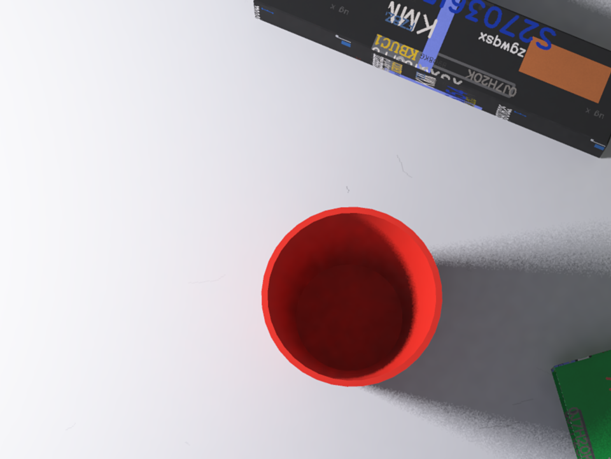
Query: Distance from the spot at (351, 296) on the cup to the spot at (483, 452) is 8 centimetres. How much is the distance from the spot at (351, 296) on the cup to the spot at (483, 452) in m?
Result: 0.08 m
